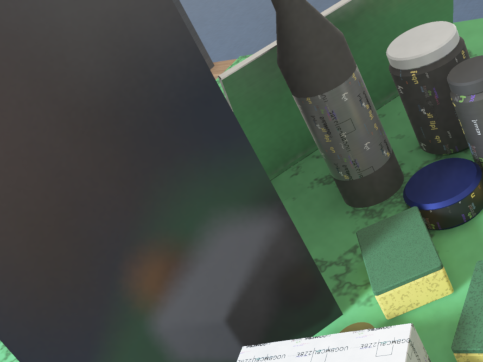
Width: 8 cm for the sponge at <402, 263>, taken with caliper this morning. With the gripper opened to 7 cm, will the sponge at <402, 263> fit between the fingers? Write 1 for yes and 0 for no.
0

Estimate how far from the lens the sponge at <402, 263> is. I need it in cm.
~84.1 cm

